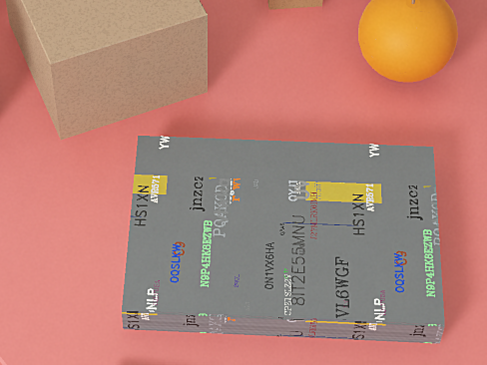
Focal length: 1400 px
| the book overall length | 0.215 meters |
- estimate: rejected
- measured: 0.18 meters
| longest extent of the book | 0.18 meters |
